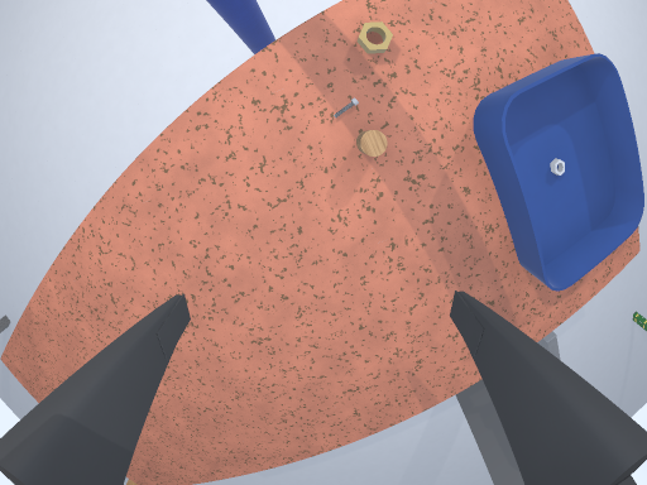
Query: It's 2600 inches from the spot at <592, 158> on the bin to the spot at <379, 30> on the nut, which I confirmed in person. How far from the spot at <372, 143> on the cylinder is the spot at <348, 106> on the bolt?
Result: roughly 2.1 inches
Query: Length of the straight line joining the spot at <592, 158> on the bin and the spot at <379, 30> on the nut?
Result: That 2600 inches doesn't fit this picture. I'd estimate 13.7 inches.
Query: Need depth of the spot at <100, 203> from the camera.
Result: roughly 13.4 inches
